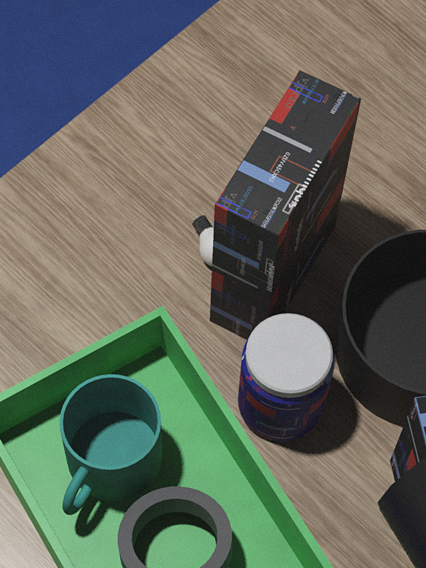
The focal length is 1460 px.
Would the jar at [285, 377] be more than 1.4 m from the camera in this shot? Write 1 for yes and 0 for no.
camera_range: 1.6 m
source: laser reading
1
